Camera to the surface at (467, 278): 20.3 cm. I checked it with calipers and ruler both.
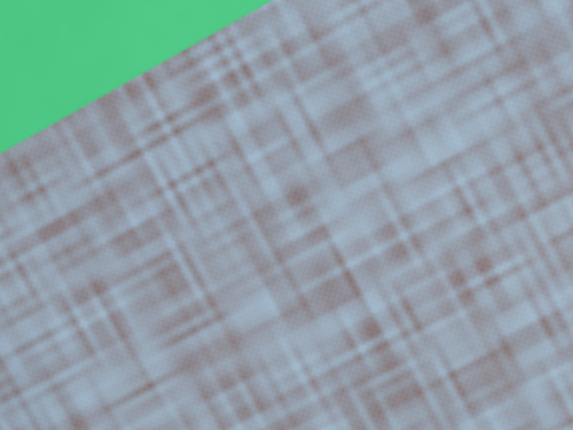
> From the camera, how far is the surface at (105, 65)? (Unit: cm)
18.7 cm
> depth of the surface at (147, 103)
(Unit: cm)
18.9 cm
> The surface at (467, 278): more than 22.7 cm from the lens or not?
no
